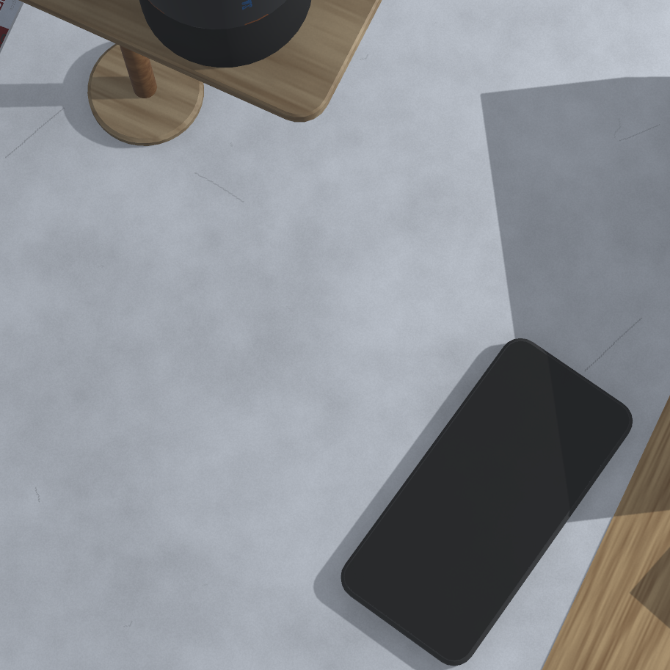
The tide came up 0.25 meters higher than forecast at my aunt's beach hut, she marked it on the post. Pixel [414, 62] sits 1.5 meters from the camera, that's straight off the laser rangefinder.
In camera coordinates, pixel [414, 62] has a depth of 1.5 meters.
